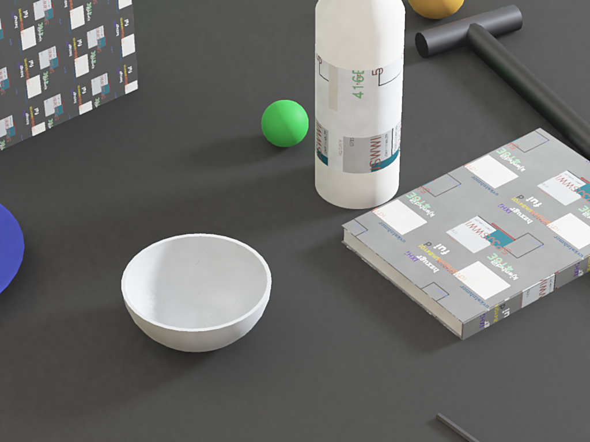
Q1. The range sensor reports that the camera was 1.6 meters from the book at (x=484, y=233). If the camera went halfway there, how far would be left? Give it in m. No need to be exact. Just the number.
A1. 0.8

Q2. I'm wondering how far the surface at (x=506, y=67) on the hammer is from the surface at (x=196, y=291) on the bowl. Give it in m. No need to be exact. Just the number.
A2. 0.4

